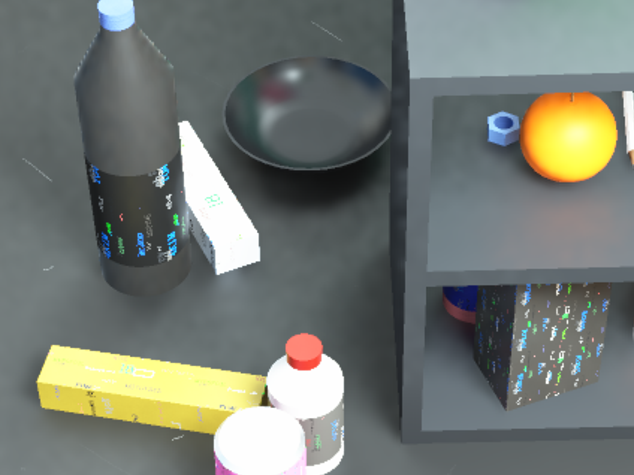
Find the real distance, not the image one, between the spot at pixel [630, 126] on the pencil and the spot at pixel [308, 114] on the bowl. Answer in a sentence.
I'd say 0.45 m.
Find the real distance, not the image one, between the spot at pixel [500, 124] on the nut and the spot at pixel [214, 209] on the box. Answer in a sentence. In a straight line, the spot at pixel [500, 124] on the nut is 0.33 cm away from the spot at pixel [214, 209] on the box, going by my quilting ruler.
I think there's been a mix-up: it looks like 0.33 m, not 0.33 cm.
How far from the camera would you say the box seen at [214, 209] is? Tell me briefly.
Roughly 1.8 m.
